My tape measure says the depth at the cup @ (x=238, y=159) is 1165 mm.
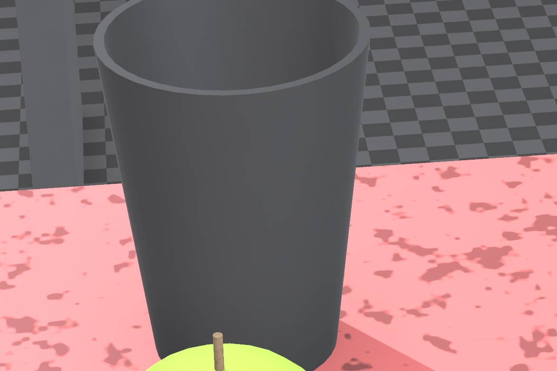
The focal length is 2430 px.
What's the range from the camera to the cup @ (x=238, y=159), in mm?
1165 mm
